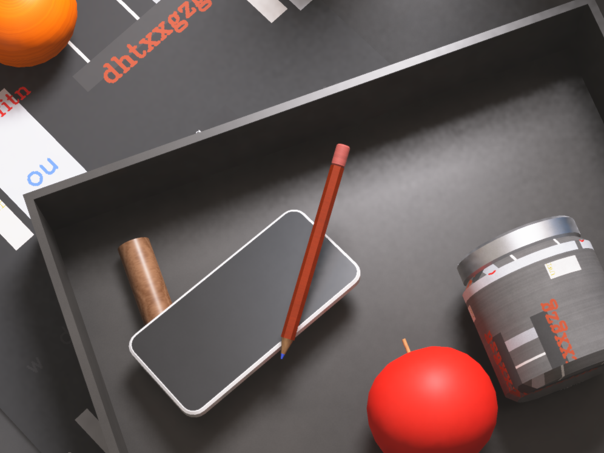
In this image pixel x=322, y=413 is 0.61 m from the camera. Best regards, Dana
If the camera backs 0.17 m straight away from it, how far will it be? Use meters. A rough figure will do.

0.78 m

